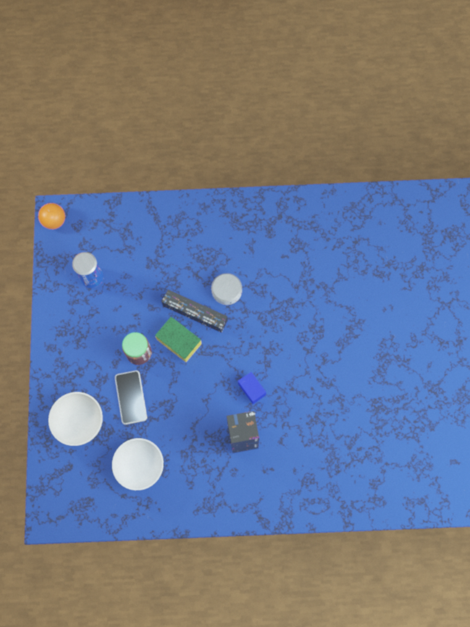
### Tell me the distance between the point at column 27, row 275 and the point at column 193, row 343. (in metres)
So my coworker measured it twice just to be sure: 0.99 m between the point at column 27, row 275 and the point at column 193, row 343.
0.99 m

